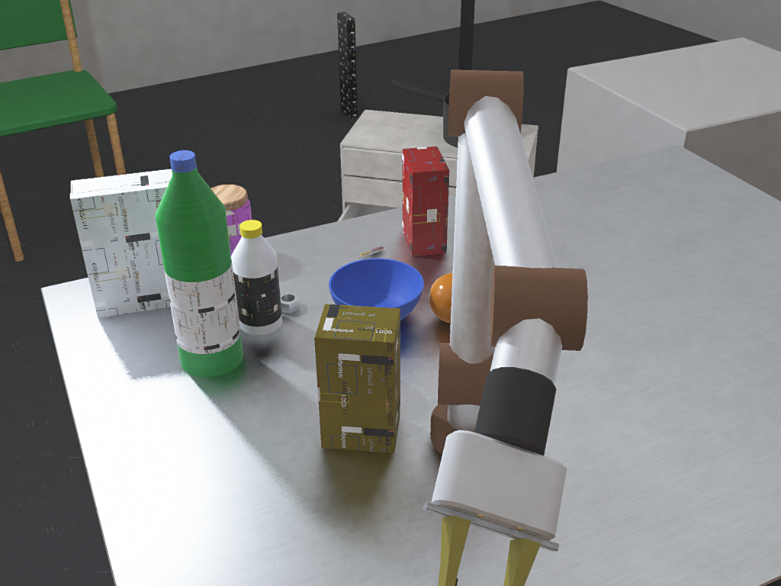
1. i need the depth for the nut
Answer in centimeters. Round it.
About 134cm.
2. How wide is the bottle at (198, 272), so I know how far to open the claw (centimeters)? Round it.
About 9cm.
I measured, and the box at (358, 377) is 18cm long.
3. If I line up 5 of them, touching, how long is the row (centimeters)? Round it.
90cm.
